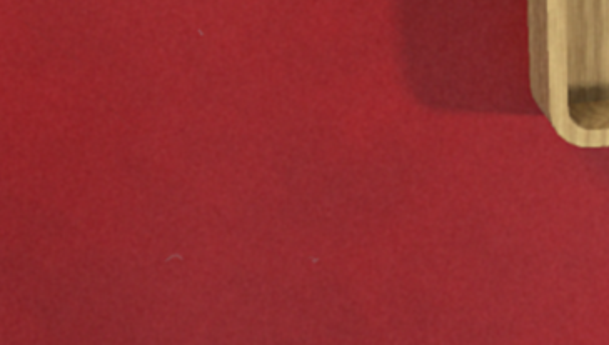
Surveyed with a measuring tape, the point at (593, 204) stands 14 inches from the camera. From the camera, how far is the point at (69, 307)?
The camera is 16.5 inches from the point at (69, 307).
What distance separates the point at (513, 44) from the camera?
13.1 inches from the camera.
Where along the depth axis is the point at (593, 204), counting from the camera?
According to the information above, 14 inches.
